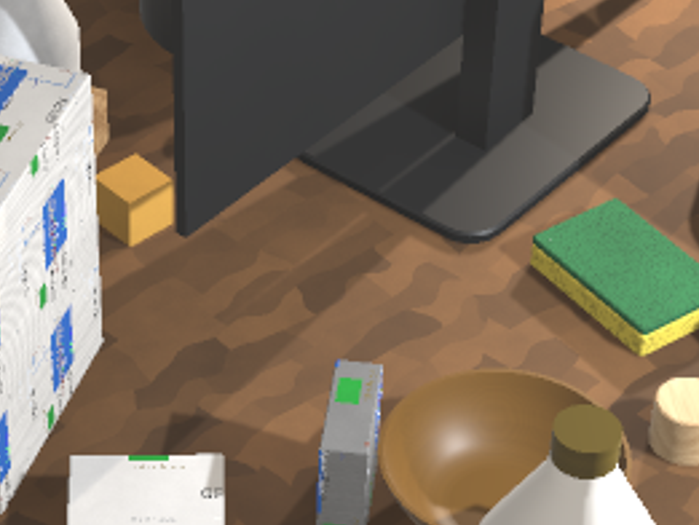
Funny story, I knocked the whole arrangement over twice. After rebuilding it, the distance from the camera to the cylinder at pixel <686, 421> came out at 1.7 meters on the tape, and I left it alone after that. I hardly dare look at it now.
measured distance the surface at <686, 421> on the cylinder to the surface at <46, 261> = 0.43 meters
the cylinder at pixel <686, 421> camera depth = 1.7 meters
